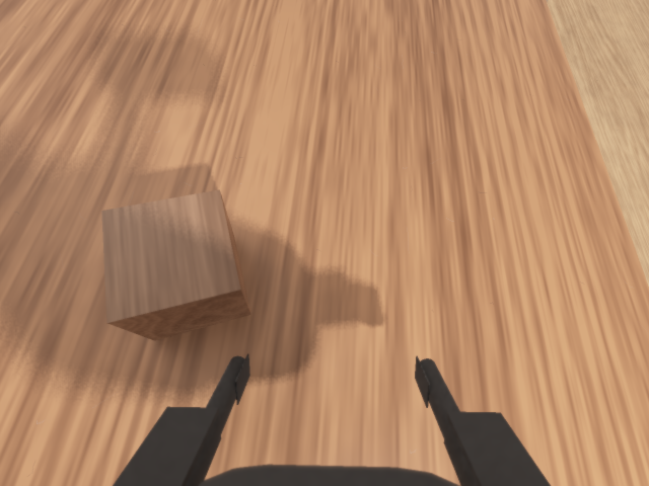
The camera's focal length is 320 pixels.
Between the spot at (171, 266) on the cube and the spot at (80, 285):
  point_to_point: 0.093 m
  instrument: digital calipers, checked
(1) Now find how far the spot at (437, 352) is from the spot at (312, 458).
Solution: 0.098 m.
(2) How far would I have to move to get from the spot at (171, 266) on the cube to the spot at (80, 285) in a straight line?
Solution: 0.093 m.
